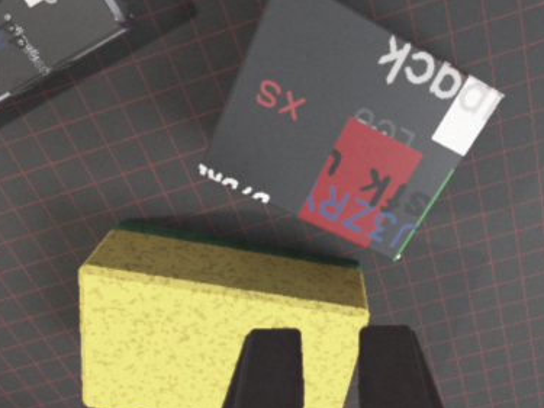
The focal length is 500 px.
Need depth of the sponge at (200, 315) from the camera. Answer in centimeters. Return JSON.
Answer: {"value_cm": 15.4}
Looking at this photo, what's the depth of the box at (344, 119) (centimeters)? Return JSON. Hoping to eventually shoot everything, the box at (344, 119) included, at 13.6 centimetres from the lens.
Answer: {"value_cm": 13}
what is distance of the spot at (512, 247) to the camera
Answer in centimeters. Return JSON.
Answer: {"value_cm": 17.4}
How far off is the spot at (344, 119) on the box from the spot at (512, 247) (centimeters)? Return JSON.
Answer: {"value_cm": 9}
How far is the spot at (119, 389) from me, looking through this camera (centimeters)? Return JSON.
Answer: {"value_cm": 16.8}
